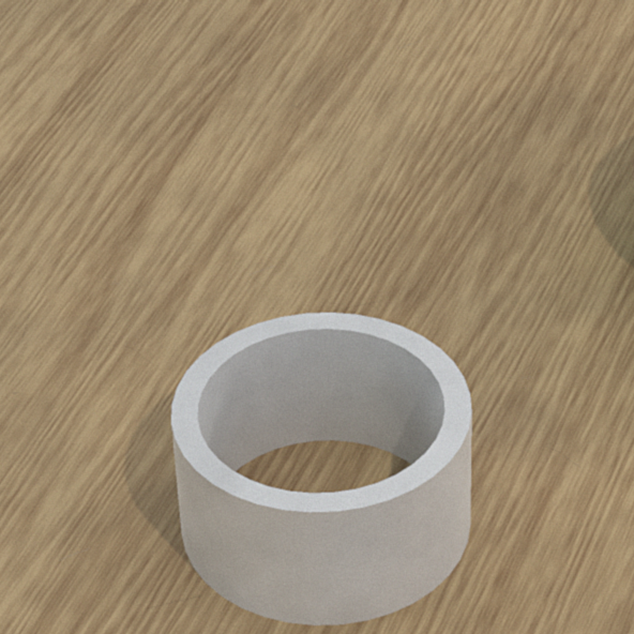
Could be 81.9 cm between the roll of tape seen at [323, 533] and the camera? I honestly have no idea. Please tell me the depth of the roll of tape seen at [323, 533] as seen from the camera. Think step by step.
Real span ≈ 8.9 cm
Opposite edges: (176, 469), (470, 469)
Span in the image = 470 - 176 = 294 px
Focal length ≈ 2540 px
Distance = focal length * real span / span in the image = 2540 * 8.9 / 294 = 76.9 cm
